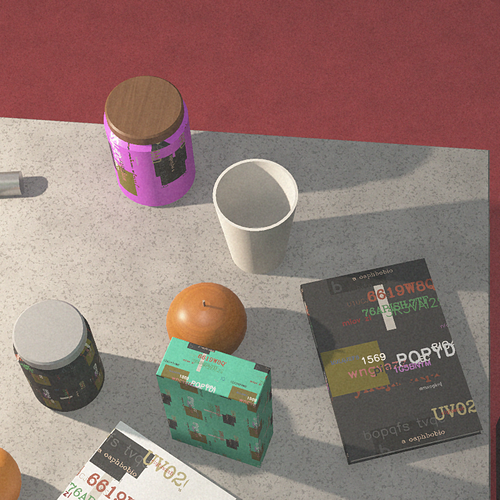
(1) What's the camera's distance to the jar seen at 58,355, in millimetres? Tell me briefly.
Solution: 1086 millimeters, roughly.
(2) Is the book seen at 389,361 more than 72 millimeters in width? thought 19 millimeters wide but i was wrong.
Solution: Yes.
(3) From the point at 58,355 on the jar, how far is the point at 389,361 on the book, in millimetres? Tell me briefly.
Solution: Roughly 336 millimeters in a straight line.
